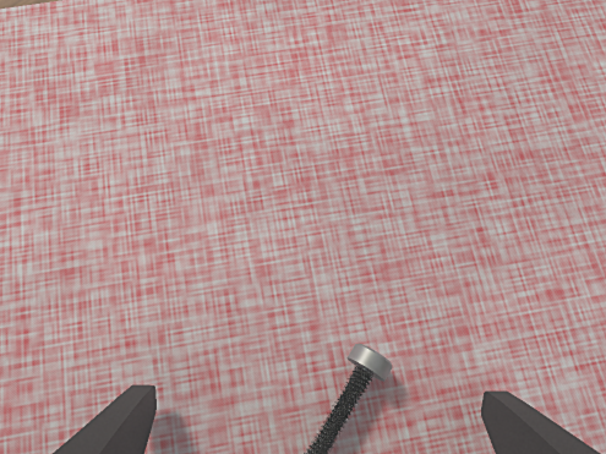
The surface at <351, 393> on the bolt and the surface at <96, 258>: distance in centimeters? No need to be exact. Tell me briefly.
Approximately 8 centimeters.
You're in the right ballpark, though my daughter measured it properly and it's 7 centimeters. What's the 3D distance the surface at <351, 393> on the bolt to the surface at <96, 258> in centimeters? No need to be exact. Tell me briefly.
Straight line: 7 centimeters.
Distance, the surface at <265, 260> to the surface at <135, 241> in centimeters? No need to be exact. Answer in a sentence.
I get 3 centimeters.
